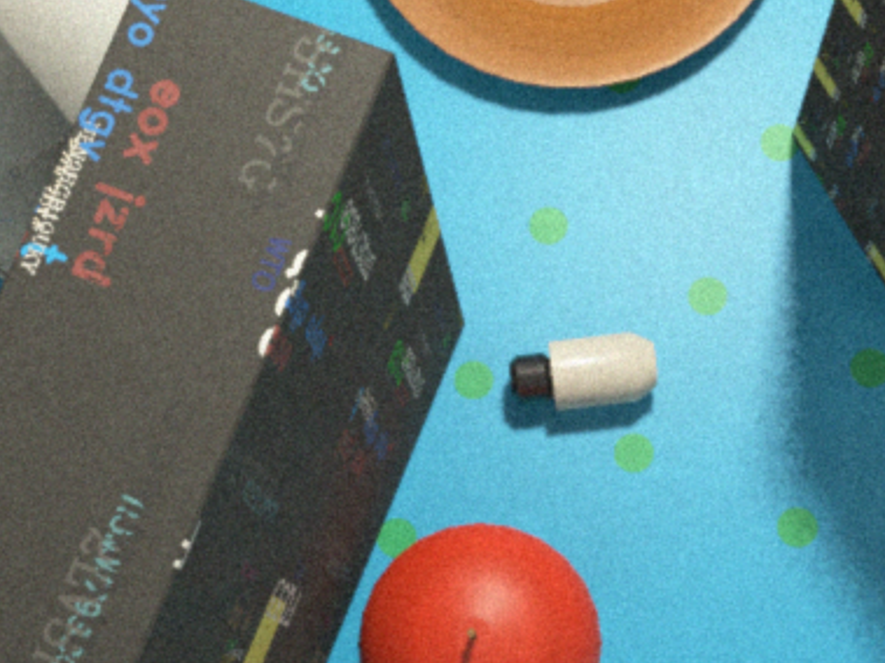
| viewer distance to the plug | 582 mm |
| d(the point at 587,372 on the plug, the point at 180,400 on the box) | 229 mm |
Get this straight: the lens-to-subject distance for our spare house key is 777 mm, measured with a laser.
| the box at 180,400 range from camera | 375 mm |
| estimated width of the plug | 21 mm |
